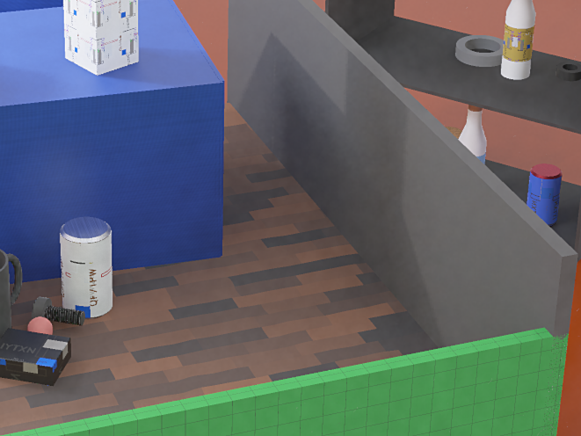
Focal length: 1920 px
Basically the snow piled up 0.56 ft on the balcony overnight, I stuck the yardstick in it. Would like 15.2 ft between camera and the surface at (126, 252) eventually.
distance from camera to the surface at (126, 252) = 8.6 ft.
